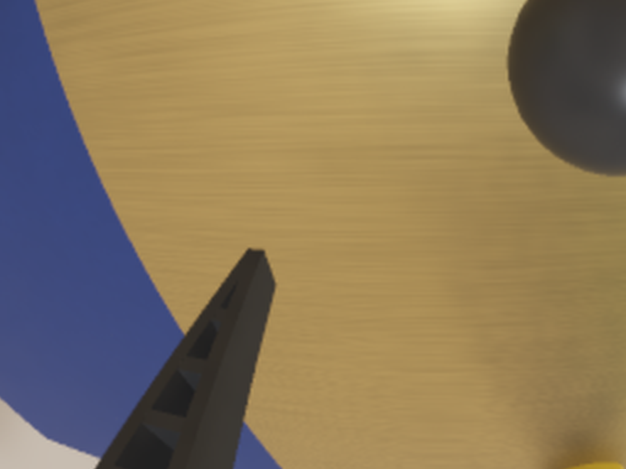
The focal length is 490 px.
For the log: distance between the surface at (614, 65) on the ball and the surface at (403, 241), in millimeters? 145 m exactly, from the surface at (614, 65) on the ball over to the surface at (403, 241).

It looks closer to 145mm, so I'd double-check that 145 m.

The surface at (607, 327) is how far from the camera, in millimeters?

~247mm

